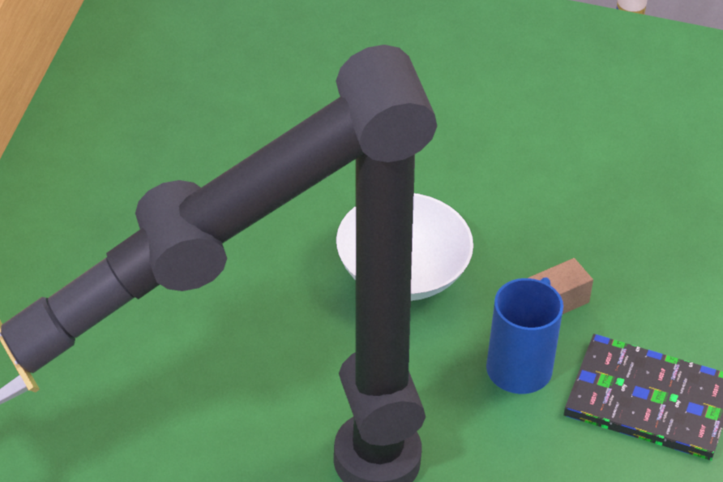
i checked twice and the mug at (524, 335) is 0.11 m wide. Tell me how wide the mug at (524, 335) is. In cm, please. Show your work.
Physical size ≈ 11.0 cm (given)
No estimate is needed, so the answer is 11.0 cm.
